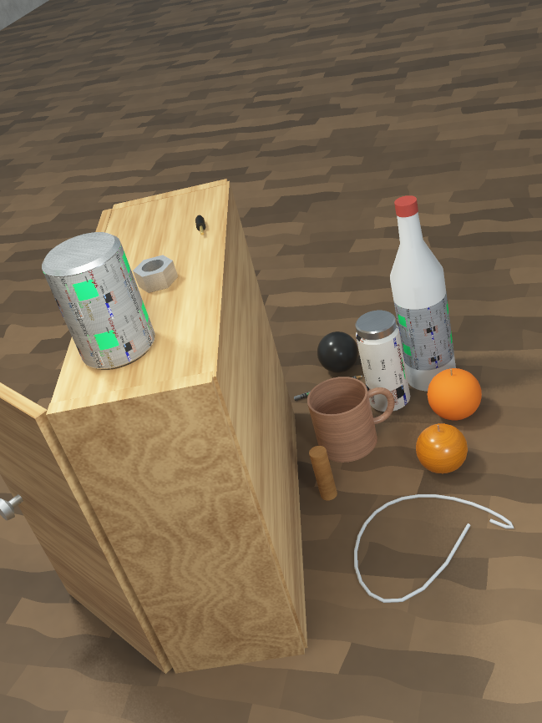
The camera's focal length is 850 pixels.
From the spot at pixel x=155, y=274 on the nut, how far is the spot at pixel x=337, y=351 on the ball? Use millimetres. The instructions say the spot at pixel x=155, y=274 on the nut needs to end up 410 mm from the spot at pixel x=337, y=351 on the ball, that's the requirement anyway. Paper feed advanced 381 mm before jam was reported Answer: About 510 mm apart.
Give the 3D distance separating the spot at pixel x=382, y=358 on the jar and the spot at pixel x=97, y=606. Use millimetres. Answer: That's roughly 514 mm.
